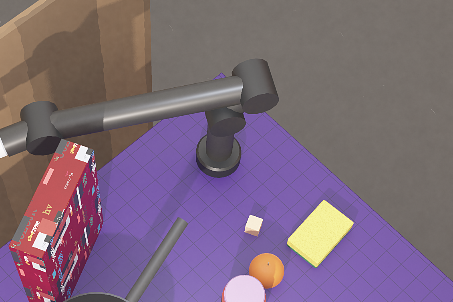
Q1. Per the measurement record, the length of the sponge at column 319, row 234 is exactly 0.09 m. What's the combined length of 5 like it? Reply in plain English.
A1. It works out to 0.45 m.

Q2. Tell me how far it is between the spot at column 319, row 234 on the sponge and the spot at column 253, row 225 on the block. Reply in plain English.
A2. 0.1 m

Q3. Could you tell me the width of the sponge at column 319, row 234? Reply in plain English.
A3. 0.06 m wide.

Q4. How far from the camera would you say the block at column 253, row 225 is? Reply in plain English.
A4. The depth is 1.44 m.

